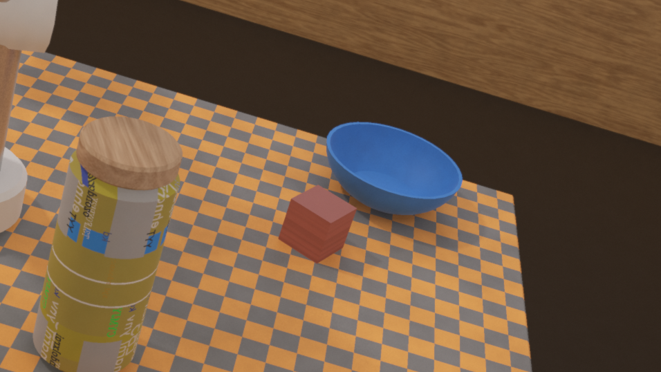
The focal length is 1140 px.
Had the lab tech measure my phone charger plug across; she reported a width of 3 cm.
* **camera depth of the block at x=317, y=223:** 86.5 cm
